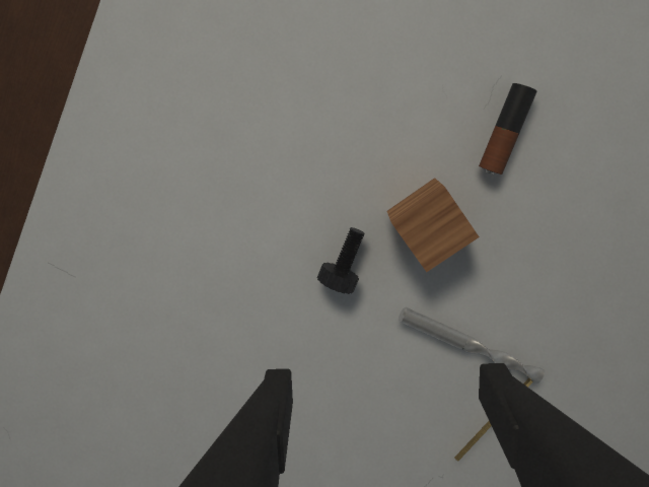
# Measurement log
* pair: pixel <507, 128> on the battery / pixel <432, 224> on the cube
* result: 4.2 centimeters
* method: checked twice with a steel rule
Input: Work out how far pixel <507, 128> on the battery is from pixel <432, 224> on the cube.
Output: 4.2 centimeters
